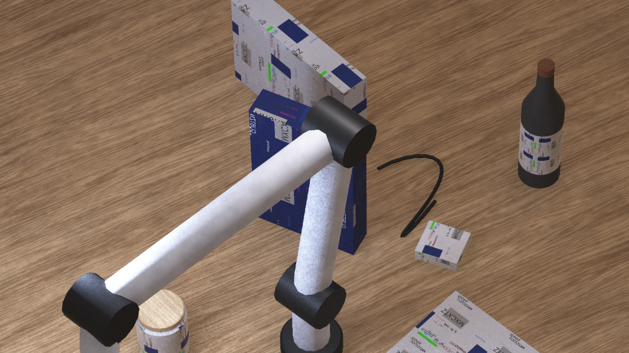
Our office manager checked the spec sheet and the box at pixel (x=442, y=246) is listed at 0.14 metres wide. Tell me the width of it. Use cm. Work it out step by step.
Actual span = 14.0 cm, as given
No estimate is needed, so the answer is 14.0 cm.
